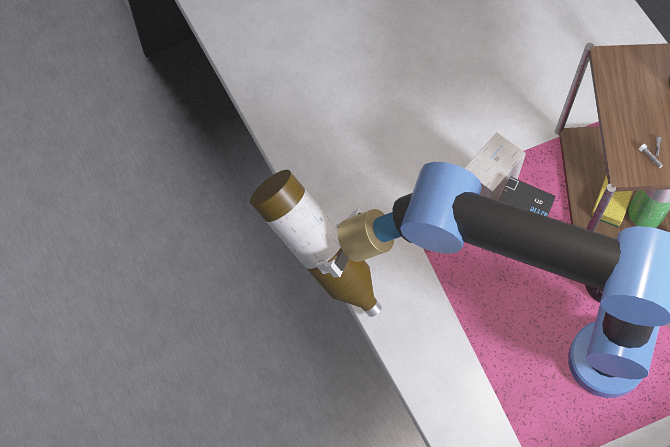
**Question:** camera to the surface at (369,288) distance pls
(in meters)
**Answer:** 2.02

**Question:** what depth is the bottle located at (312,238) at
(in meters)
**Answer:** 1.94

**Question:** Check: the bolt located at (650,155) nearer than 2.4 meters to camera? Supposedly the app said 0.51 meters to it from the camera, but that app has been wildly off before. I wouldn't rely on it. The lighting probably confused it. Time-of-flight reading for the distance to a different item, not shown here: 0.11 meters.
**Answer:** Yes

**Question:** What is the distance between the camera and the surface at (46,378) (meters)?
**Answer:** 2.96

